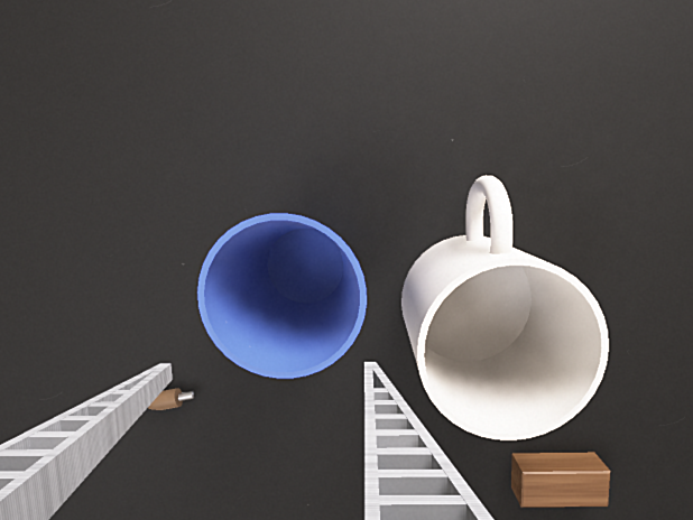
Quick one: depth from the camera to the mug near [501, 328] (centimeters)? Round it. Around 32 cm
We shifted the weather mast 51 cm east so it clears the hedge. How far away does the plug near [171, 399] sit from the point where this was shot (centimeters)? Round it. Around 32 cm
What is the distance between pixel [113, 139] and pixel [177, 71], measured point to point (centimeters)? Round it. Around 6 cm
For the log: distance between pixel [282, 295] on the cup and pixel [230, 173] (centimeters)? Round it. Around 8 cm
